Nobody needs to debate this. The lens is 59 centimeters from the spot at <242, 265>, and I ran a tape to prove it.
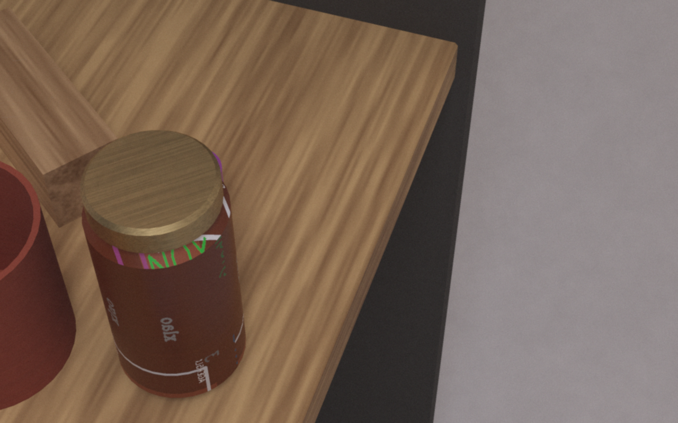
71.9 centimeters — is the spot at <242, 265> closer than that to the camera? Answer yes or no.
Yes
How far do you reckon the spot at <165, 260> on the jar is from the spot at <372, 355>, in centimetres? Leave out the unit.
55.3
